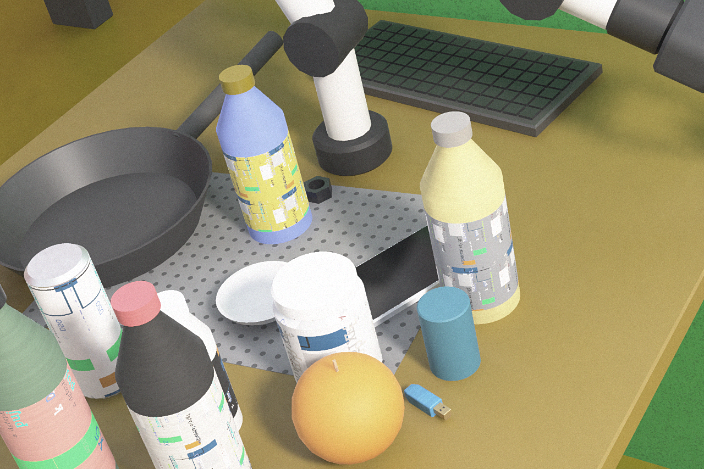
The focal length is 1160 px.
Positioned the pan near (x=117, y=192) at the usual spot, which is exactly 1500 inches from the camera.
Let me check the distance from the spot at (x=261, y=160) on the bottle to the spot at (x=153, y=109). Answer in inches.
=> 14.1 inches
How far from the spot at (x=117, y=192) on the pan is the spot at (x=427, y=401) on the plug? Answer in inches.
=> 19.2 inches
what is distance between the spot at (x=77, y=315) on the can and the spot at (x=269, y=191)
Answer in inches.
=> 9 inches
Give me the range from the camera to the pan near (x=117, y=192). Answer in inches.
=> 1500 inches can't be right. It looks like about 48.4 inches.
